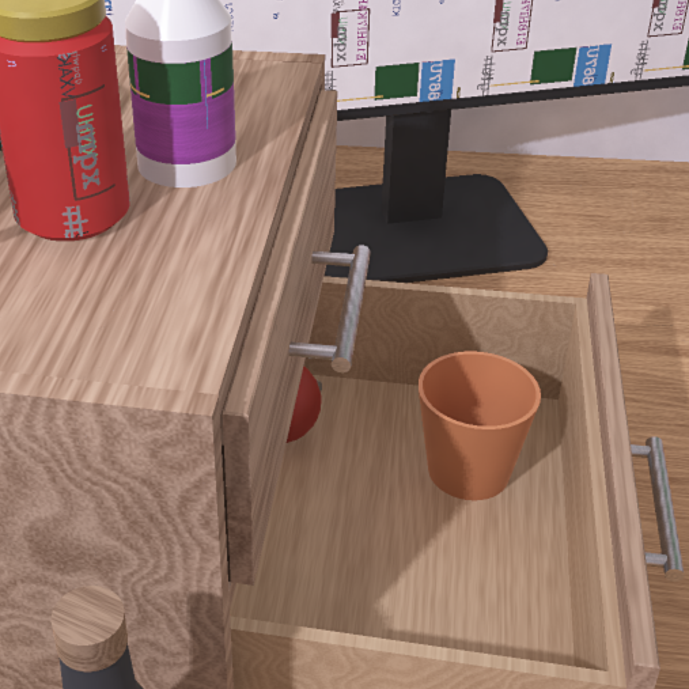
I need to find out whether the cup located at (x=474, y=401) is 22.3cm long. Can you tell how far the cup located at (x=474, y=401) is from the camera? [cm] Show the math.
True size ≈ 10.3 cm
Opposite edges: (479, 352), (479, 499)
Apparent size = 499 - 352 = 147 px
Focal length ≈ 1110 px
Distance = focal length * true size / apparent size = 1110 * 10.3 / 147 = 77.8 cm
